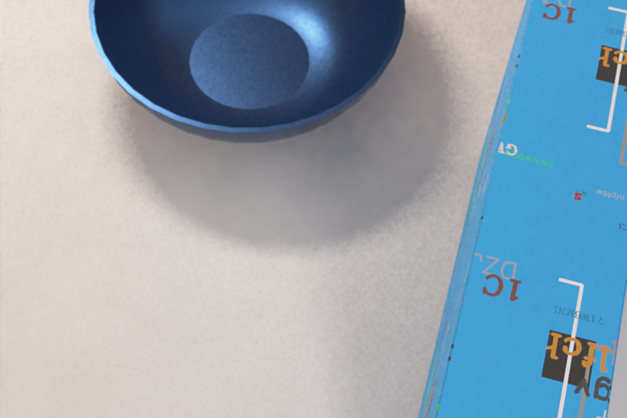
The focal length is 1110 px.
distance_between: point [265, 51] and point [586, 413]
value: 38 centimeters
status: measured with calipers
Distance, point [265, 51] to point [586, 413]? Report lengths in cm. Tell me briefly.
38 centimeters

